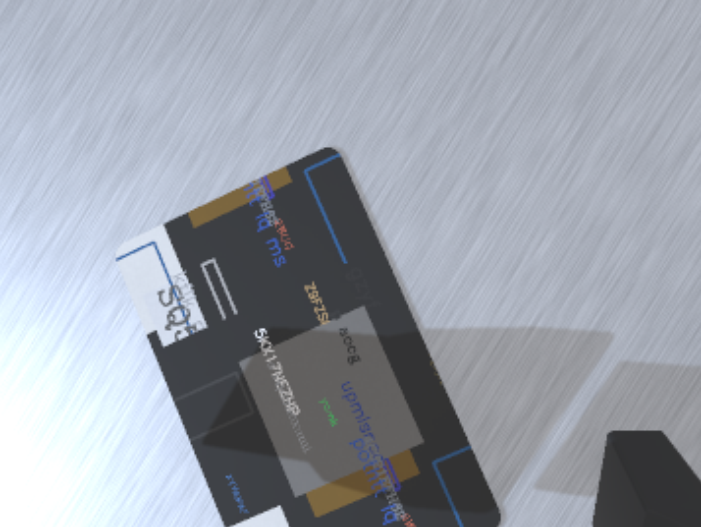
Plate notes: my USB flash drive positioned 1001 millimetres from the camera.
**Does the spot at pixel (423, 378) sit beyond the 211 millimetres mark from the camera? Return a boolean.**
False

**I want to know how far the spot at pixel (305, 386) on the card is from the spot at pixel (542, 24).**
90 millimetres

